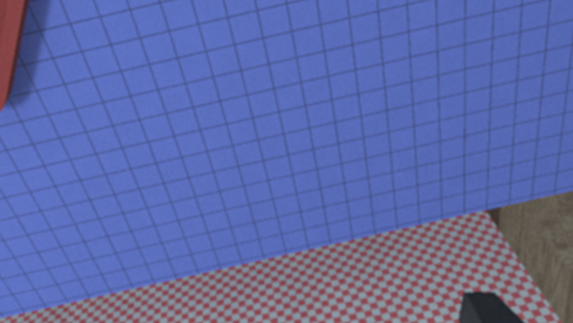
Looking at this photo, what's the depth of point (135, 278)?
Its depth is about 44.1 cm.
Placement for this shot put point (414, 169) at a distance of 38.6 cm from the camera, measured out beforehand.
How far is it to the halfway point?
Going by the figure you gave, it's 19.3 cm.
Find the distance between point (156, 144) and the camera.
34.5 cm.
